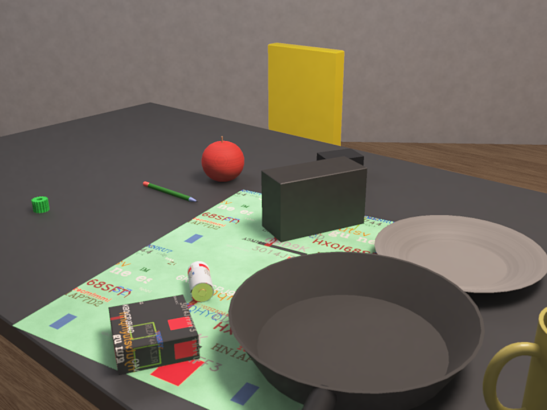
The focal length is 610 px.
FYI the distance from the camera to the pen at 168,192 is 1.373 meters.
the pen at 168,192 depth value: 1.373 meters.
